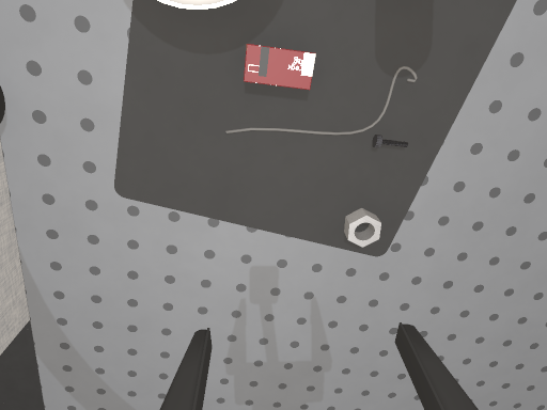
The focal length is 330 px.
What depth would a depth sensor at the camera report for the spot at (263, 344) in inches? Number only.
19.7
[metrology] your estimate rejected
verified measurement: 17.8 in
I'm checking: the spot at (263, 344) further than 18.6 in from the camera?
no
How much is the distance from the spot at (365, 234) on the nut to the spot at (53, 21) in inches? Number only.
14.1
